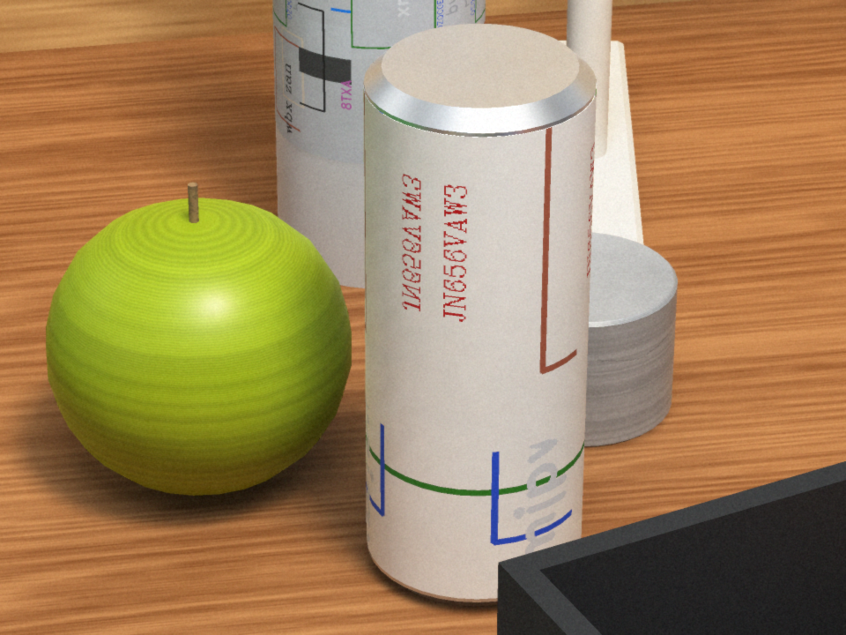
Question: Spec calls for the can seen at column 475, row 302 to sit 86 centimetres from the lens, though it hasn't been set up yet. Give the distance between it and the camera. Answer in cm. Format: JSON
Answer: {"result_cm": 70.5}

